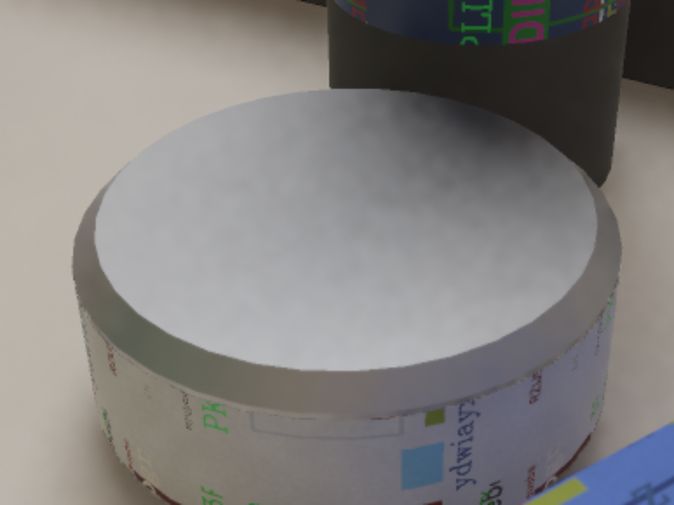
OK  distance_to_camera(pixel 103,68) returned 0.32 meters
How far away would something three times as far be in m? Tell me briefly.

That comes to 0.96 meters.

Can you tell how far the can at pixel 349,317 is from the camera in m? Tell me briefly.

Measured from the camera, the can at pixel 349,317 is 0.181 meters away.

